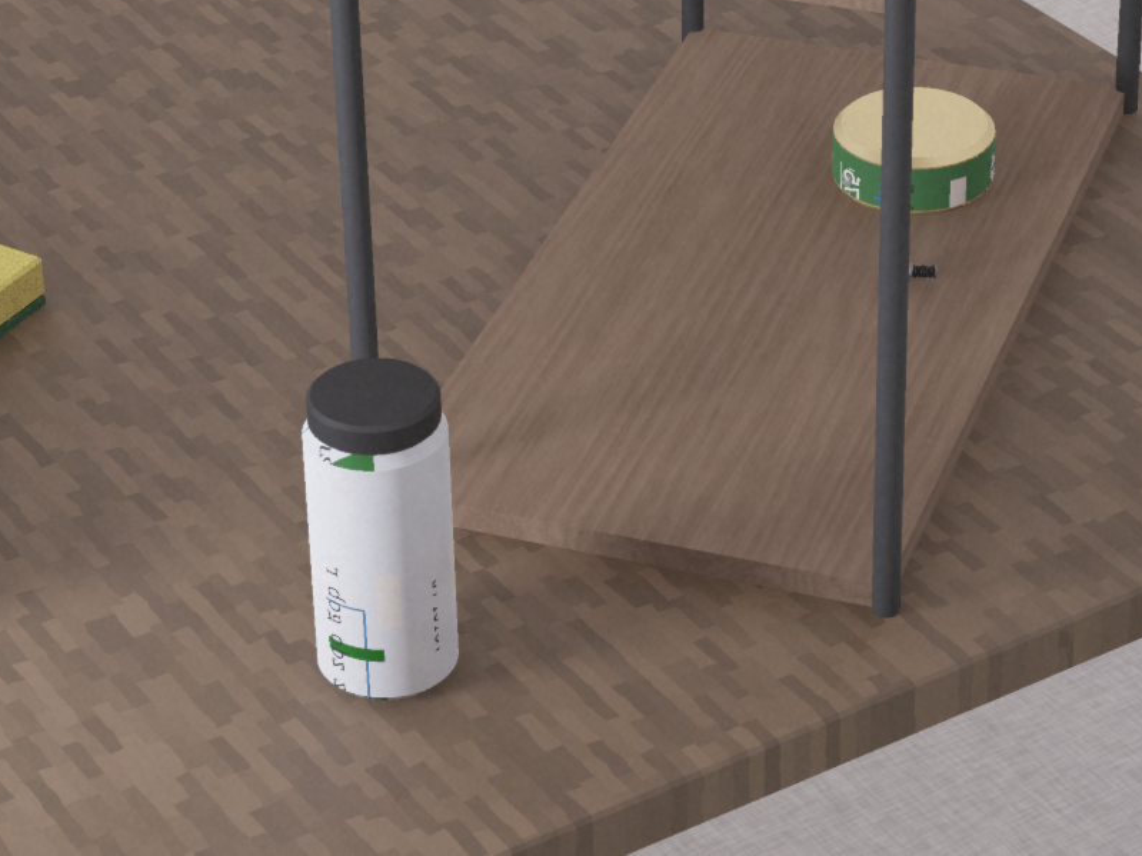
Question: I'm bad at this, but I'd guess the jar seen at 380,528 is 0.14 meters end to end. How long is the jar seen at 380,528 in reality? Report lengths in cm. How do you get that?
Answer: Depth ≈ 169.5 cm
Opposite edges: (370, 359), (393, 698)
Size in pixels = √((393 − 370)² + (698 − 359)²) = 340 px
Focal length ≈ 3860 px
True size = depth × size in pixels ÷ focal length = 169.5 × 340 ÷ 3860 = 14.9 cm
